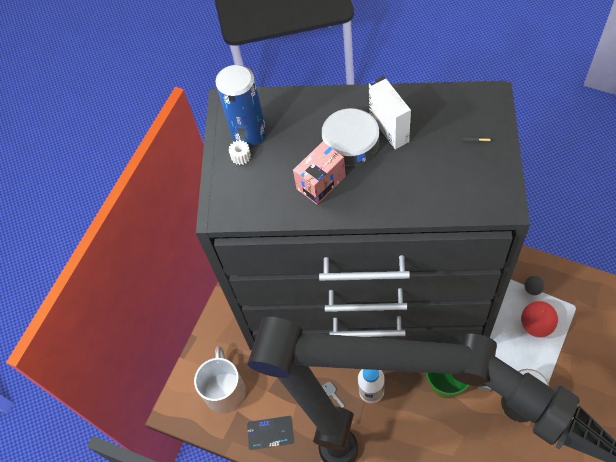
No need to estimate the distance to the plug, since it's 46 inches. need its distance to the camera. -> 46 inches
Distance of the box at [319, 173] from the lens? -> 42.9 inches
